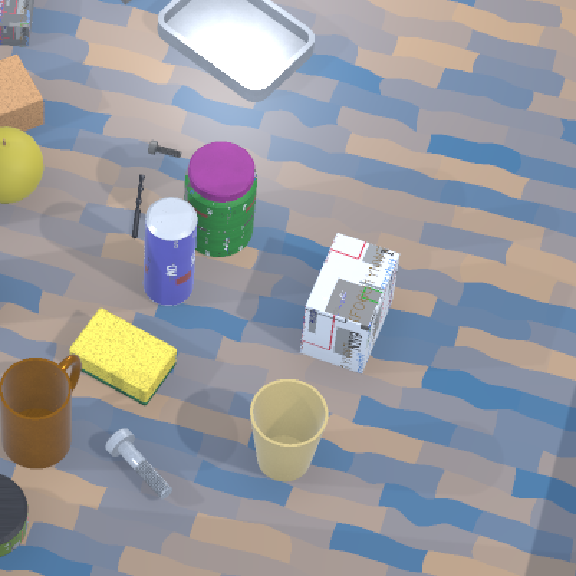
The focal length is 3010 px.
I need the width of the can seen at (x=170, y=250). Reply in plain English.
0.05m or so.
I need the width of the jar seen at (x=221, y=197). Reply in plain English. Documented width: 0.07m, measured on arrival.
Based on your figure, 0.07m.
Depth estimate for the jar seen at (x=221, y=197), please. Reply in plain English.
That's 2.96m.
